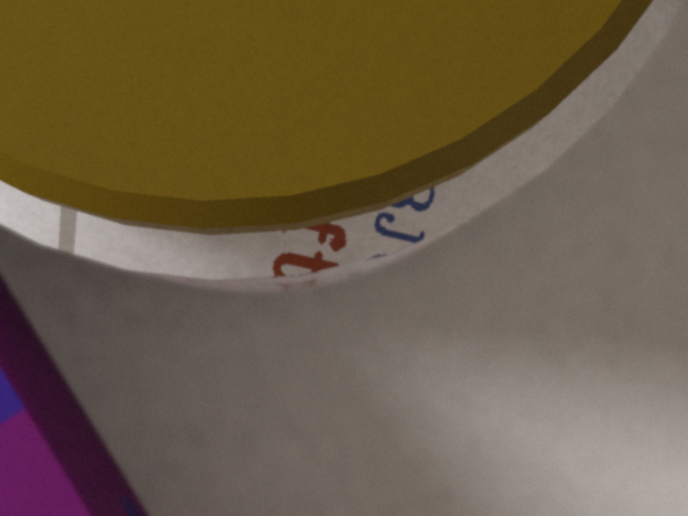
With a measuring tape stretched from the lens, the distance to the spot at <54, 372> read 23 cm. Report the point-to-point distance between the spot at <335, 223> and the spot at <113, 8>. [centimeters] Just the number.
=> 2.6
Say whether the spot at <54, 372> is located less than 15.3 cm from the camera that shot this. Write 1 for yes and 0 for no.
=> 0
